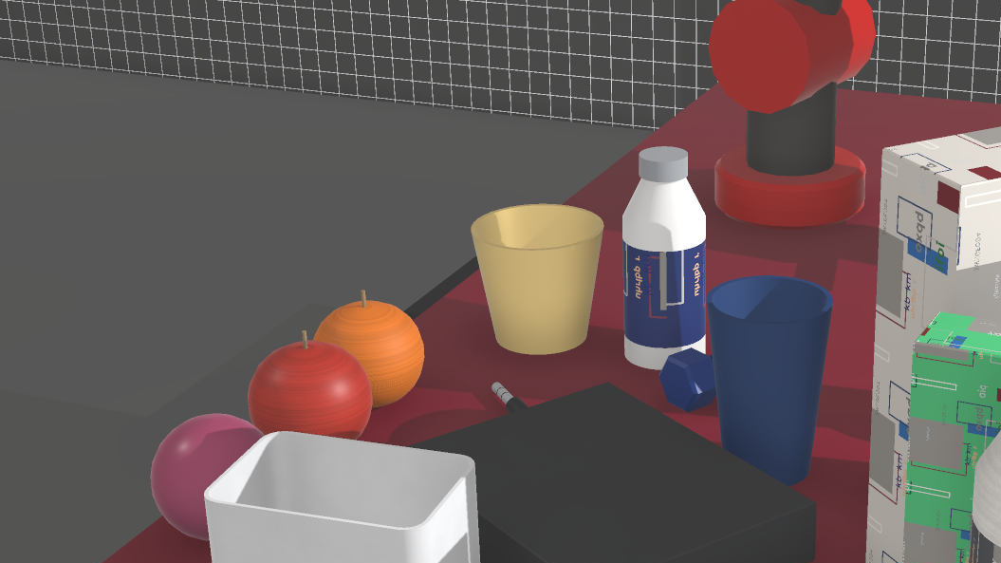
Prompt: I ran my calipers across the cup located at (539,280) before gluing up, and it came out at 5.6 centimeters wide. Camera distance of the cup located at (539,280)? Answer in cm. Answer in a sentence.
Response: The range from the camera to the cup located at (539,280) is 92.8 centimeters.

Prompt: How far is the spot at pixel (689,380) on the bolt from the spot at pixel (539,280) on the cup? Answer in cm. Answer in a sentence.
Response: The direct distance between the spot at pixel (689,380) on the bolt and the spot at pixel (539,280) on the cup works out to 9.9 centimeters.

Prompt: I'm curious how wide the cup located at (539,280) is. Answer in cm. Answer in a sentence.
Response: The width of the cup located at (539,280) is 5.6 centimeters.

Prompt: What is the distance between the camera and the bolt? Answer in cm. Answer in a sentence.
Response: The range from the camera to the bolt is 87.8 centimeters.

